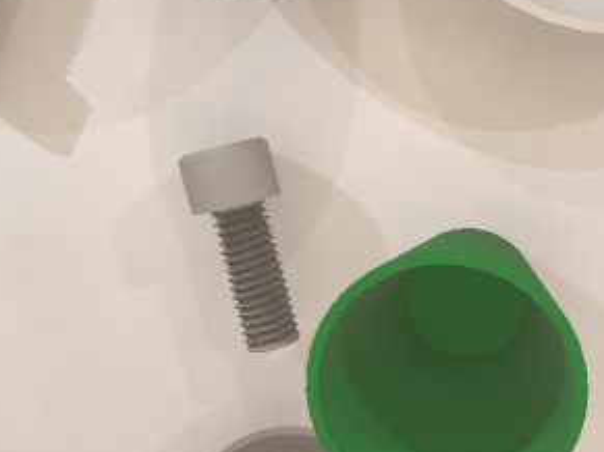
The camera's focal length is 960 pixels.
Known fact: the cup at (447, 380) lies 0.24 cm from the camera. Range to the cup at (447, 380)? That 0.24 cm doesn't fit this picture. I'd estimate 31 cm.
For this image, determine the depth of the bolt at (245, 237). 32.3 cm.
